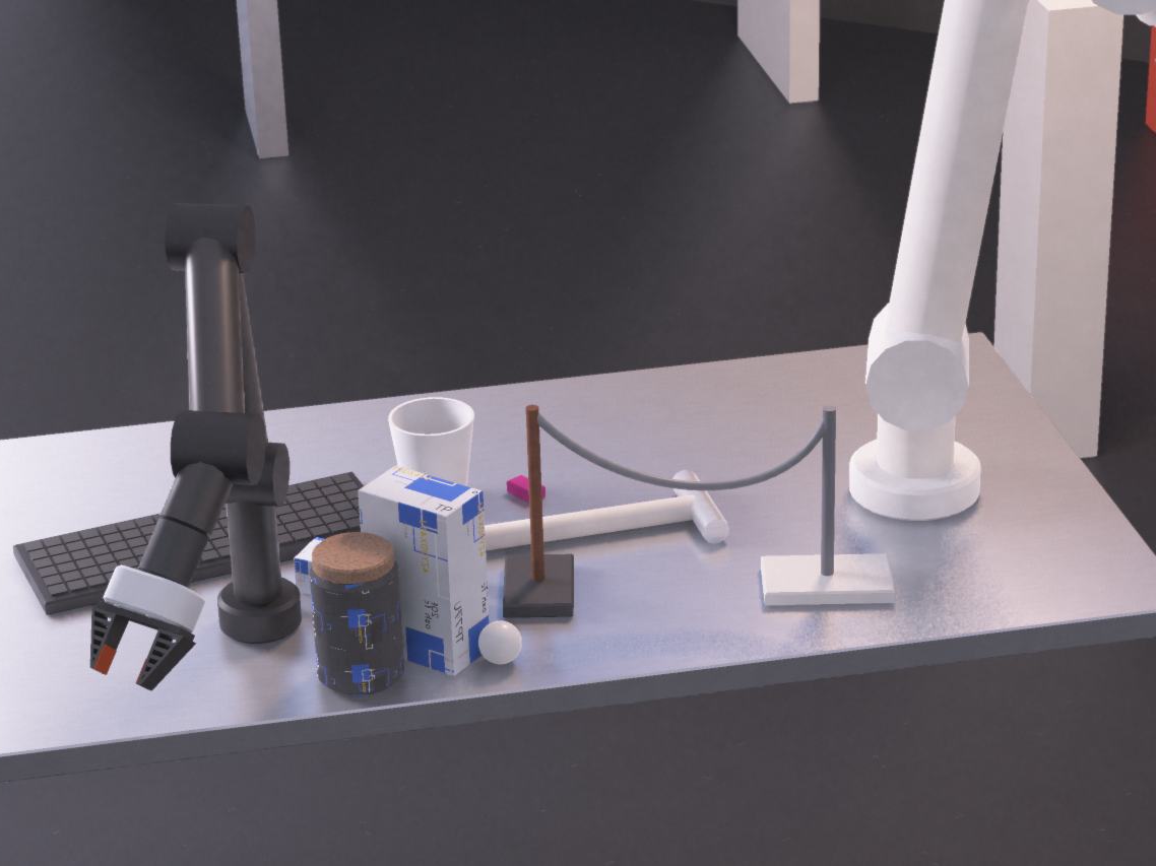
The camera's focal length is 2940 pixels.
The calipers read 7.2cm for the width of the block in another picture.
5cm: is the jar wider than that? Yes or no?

yes

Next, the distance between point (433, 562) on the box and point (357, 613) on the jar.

About 8cm apart.

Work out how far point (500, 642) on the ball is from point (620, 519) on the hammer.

I'd say 28cm.

